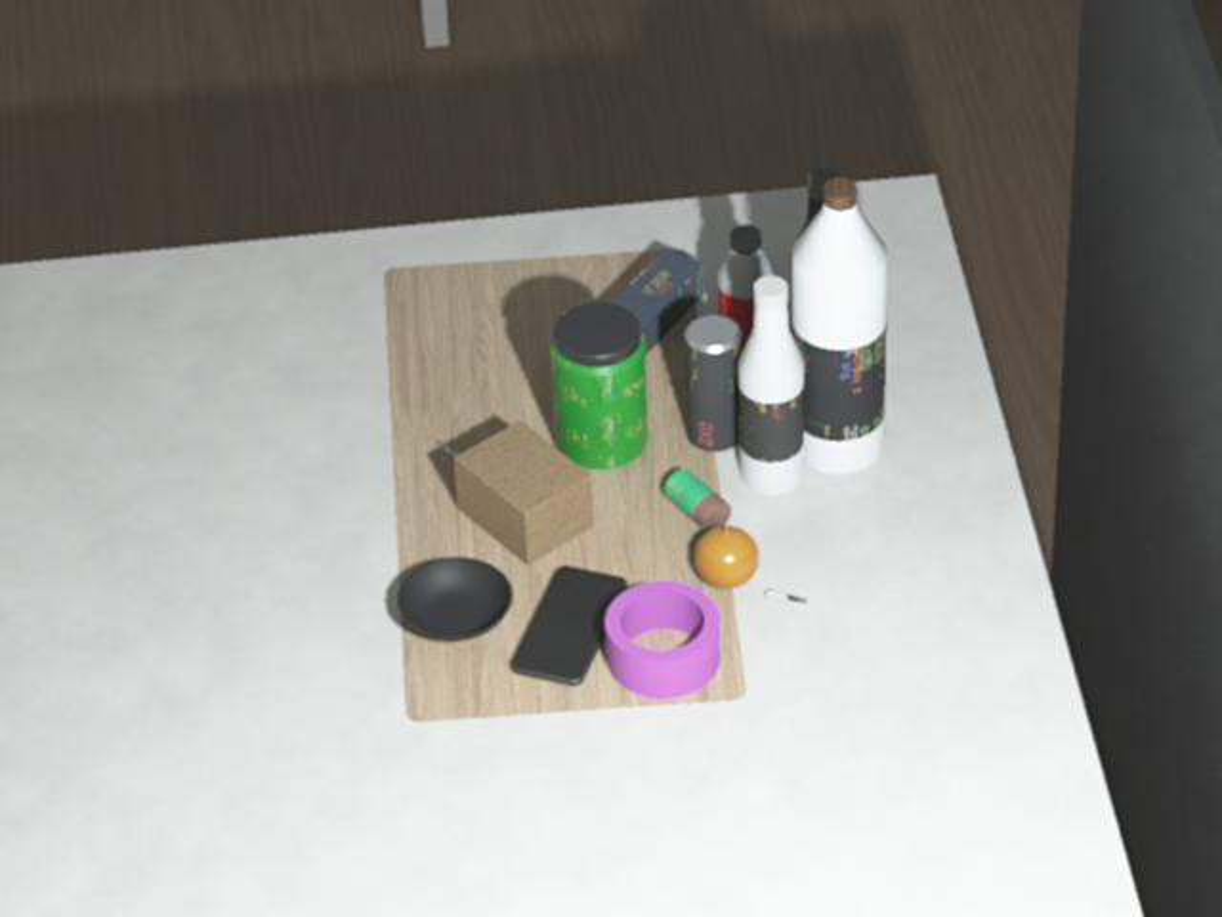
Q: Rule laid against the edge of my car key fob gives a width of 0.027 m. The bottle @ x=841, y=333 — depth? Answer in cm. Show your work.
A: Actual span ≈ 8.5 cm
Endpoints: (793, 325), (884, 325)
Span in the image = 884 - 793 = 91 px
Focal length ≈ 4450 px
Depth = focal length * actual span / span in the image = 4450 * 8.5 / 91 = 415.7 cm
